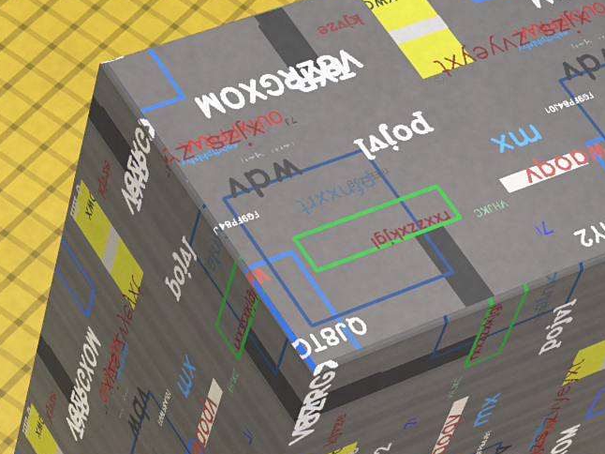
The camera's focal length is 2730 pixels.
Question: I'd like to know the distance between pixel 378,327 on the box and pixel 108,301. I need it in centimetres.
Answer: 6.2 cm.

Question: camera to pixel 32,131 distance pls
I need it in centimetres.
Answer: 59.8 cm.

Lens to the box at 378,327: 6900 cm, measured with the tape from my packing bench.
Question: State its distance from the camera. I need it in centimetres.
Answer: About 38.8 cm, going by the photo. Is 6900 cm a typo?

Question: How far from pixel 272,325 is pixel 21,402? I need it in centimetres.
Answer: 17.5 cm.

